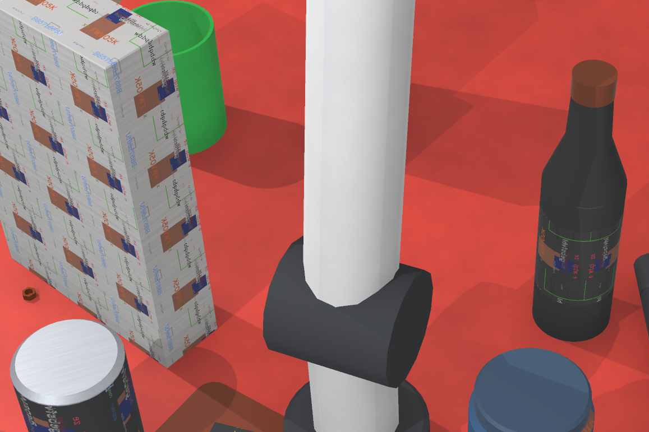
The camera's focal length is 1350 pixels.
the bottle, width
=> 0.058 m.
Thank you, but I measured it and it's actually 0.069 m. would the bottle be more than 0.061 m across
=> Yes.
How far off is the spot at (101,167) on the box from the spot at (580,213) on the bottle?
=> 0.387 m.
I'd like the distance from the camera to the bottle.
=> 1.103 m.
